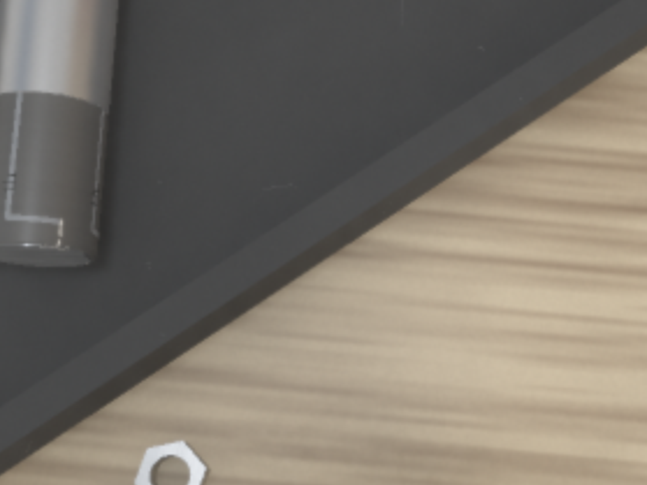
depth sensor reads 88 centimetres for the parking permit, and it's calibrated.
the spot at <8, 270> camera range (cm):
18.9
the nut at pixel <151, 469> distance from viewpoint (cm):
17.9
